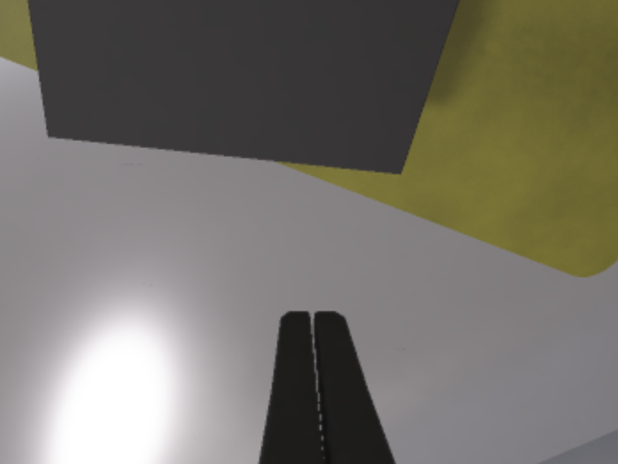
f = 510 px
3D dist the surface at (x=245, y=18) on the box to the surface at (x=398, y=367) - 27.8 cm.
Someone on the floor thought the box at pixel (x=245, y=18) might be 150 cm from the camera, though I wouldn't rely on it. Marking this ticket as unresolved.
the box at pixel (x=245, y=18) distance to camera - 15.5 cm.
